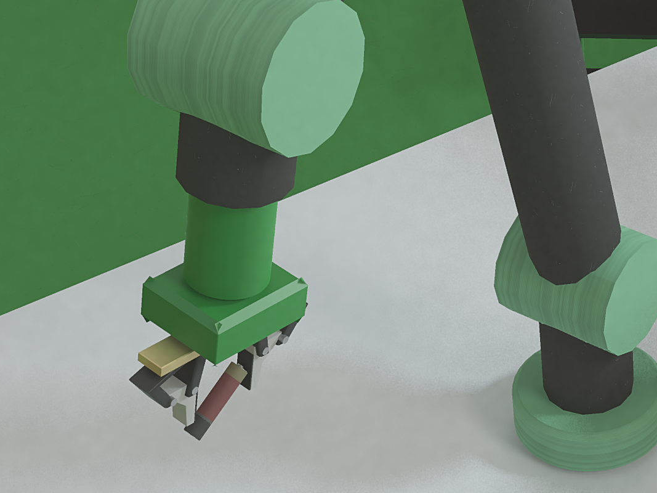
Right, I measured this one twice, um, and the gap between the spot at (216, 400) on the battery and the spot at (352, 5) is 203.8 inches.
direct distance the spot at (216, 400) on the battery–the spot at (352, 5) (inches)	203.8
